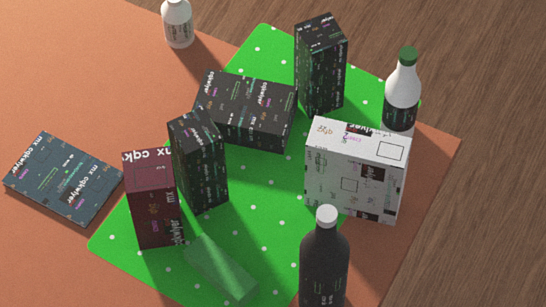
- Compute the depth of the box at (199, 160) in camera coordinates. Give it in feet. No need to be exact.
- 6 ft
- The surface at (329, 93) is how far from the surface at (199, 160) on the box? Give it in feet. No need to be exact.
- 1 ft
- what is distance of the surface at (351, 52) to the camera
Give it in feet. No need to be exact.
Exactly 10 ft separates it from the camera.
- 10 ft
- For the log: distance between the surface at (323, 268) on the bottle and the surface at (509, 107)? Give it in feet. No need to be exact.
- 5 ft
